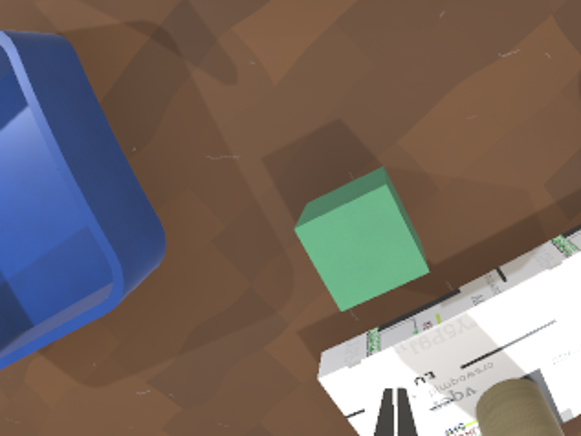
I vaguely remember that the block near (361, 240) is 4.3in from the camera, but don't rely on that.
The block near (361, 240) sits 7.6in from the camera.
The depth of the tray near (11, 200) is 10.2in.
